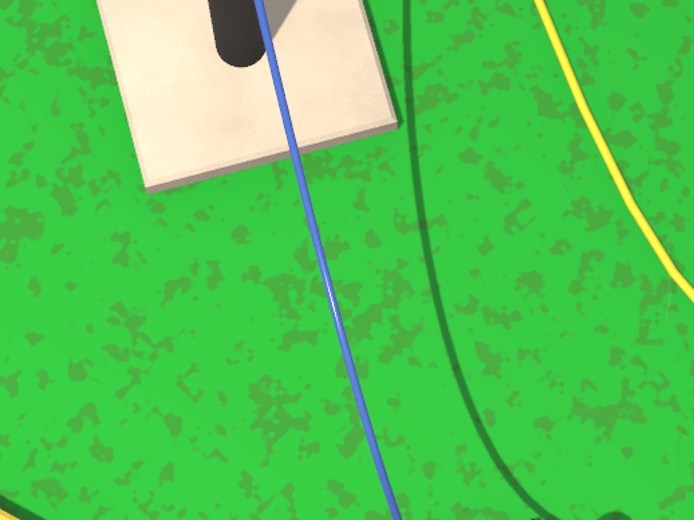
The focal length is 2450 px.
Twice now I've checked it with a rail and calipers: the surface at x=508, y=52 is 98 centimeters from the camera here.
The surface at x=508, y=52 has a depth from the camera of 98 centimeters.
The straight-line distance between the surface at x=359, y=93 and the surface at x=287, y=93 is 3 centimeters.
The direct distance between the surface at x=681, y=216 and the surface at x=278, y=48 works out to 17 centimeters.
